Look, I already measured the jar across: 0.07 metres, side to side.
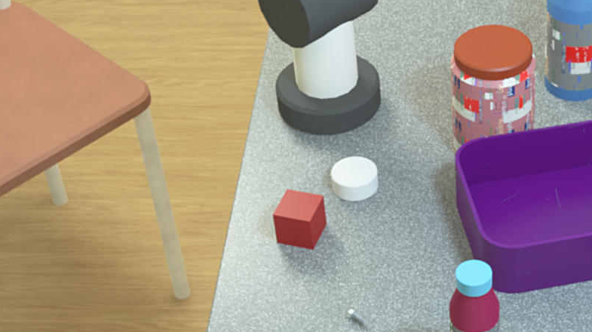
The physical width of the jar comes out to 0.07 metres.
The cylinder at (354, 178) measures 0.04 metres across.
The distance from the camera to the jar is 1.1 metres.
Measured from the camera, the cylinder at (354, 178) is 1.14 metres away.
